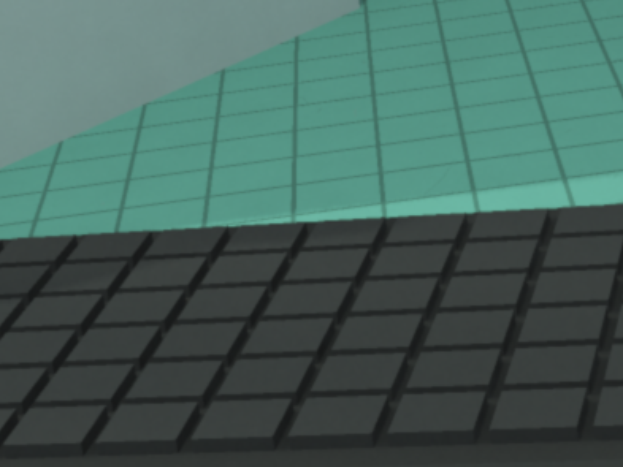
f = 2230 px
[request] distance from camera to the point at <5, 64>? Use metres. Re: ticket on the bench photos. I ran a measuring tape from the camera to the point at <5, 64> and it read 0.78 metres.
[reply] It's 0.78 metres away.
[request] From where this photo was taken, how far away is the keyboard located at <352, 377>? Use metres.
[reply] Depth: 0.527 metres.
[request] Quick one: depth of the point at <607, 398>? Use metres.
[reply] 0.496 metres from the camera.
